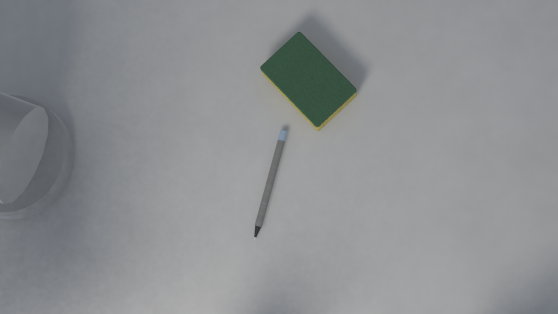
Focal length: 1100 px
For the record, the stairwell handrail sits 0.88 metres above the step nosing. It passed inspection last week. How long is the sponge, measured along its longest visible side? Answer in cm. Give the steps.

Depth ≈ 121.6 cm
Endpoints: (278, 49), (339, 112)
Span in the image = sqrt((339 - 278)^2 + (112 - 49)^2) = 88 px
Actual span = depth * span in the image / focal length = 121.6 * 88 / 1100 = 9.7 cm
